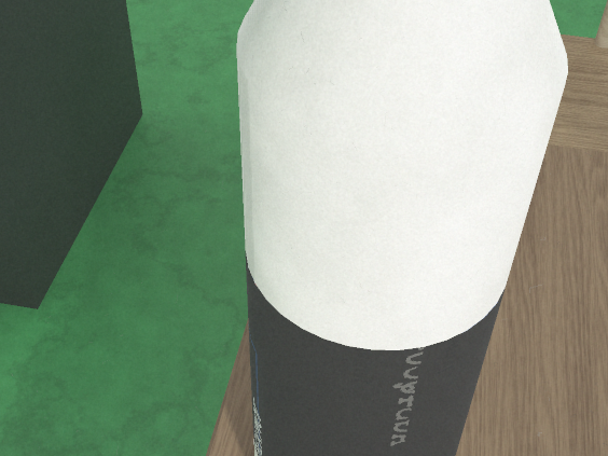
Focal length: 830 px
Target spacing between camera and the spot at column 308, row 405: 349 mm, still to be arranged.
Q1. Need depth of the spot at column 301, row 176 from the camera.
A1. 210 mm

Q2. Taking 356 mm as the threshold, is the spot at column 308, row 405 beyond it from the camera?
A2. no

